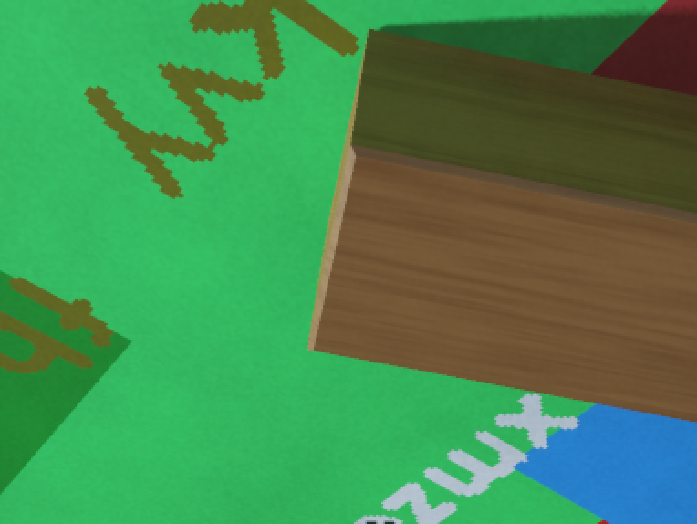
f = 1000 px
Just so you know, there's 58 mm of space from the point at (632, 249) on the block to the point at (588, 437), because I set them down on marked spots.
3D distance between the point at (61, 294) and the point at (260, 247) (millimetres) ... 29
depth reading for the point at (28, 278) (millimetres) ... 132
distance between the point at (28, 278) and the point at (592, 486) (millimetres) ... 86
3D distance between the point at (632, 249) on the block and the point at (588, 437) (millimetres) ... 58
